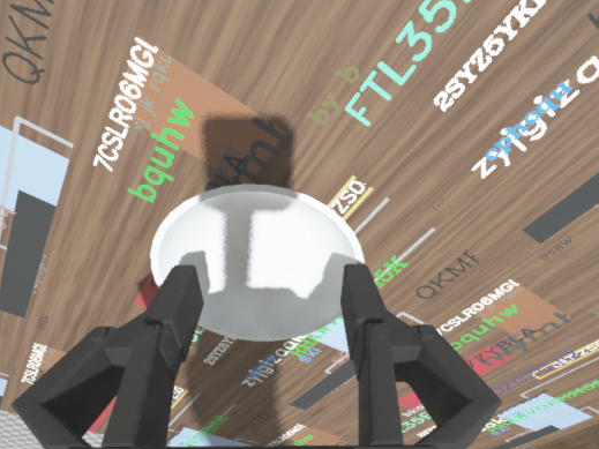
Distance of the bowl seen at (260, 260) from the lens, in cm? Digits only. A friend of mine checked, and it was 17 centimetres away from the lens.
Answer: 17
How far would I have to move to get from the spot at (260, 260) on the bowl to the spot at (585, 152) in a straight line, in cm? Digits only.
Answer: 16.7
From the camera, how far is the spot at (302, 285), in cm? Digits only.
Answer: 17.8
